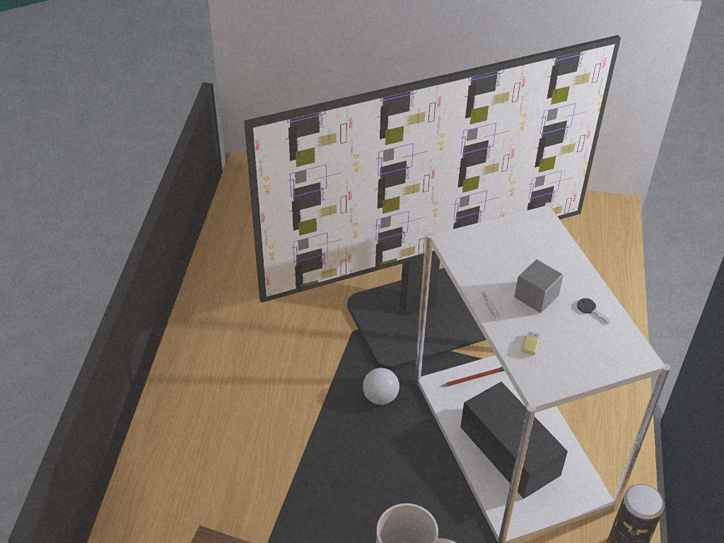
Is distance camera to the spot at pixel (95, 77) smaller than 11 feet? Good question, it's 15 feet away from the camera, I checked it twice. No
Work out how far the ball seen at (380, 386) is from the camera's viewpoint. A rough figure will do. 7 feet.
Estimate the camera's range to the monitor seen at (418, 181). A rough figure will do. Depth: 7 feet.
